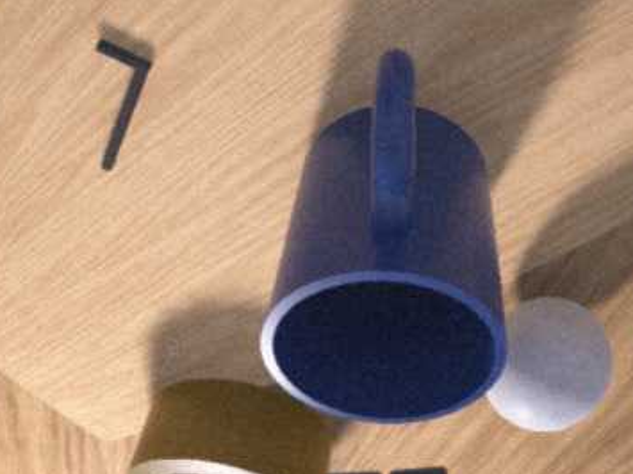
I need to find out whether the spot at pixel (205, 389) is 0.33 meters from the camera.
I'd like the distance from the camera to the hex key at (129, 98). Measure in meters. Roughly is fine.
The camera is 0.21 meters from the hex key at (129, 98).

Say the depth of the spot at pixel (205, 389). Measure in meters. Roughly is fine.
Looks like 0.32 meters.

